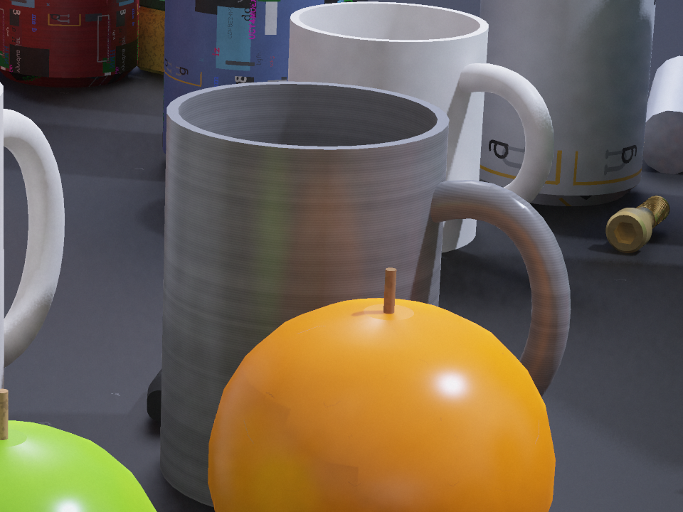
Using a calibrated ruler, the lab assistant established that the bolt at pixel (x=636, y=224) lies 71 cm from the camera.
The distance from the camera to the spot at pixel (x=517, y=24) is 74.7 cm.
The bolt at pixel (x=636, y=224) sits 71 cm from the camera.
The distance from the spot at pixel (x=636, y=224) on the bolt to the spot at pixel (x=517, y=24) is 8.3 cm.
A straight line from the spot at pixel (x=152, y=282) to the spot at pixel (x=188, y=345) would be 16.1 cm long.
